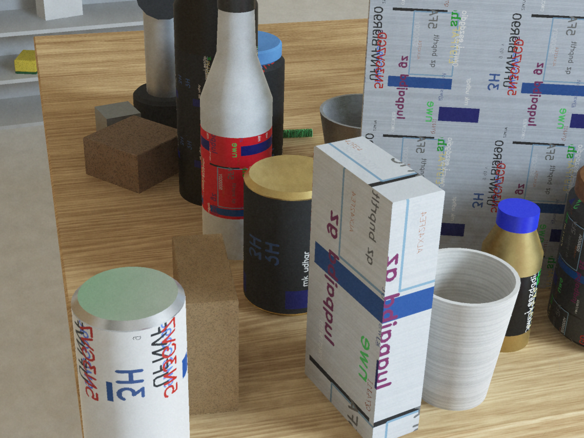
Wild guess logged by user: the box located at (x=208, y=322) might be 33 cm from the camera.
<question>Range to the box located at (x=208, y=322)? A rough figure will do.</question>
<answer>~62 cm.</answer>
